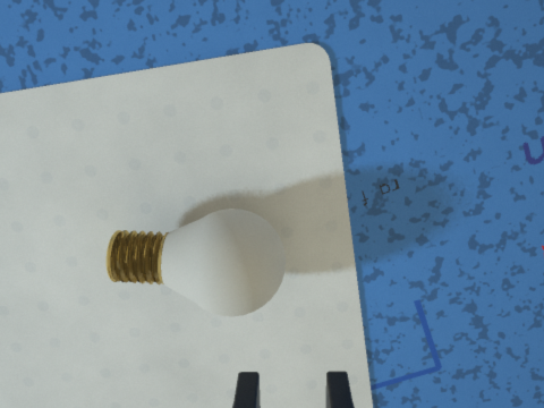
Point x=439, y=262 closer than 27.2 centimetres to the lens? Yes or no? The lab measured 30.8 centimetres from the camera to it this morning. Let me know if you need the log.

No

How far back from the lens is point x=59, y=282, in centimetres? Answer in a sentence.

The range from the camera to point x=59, y=282 is 32.5 centimetres.

